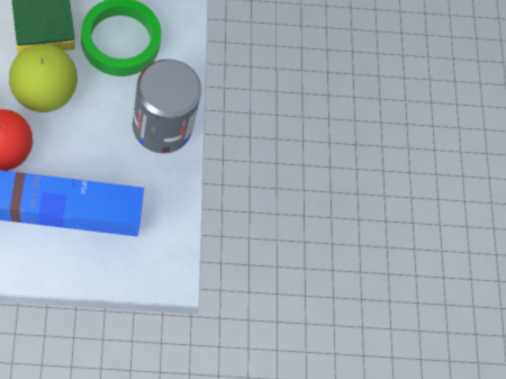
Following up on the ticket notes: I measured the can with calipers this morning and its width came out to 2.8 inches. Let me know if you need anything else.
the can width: 2.8 inches
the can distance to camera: 47.3 inches
